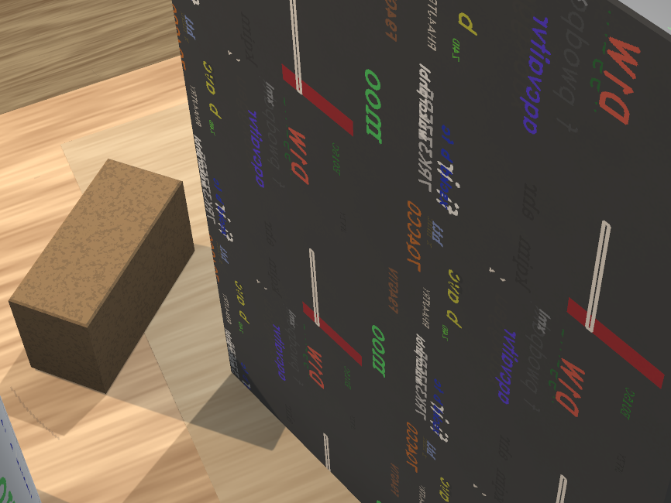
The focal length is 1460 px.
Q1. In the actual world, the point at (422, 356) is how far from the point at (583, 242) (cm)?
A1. 11.3 centimetres

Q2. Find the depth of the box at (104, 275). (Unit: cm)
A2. 56.7 centimetres

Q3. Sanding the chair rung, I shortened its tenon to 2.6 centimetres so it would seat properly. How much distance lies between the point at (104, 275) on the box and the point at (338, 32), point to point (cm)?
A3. 22.8 centimetres

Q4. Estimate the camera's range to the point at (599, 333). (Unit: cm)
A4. 34.7 centimetres

